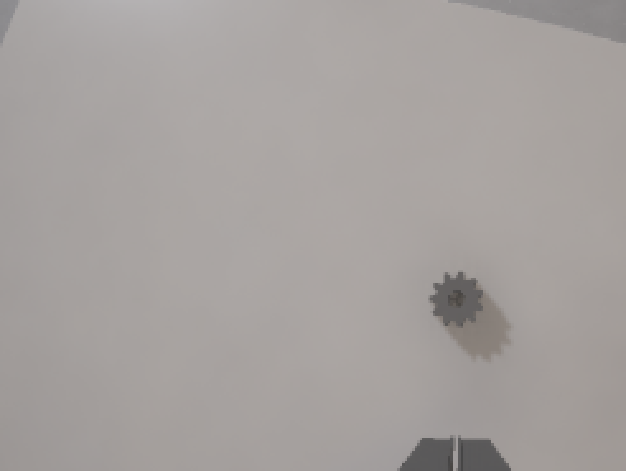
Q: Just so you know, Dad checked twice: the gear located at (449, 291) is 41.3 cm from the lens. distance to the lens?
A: It's 41.3 cm, as stated.
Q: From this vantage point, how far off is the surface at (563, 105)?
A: 42.6 cm.
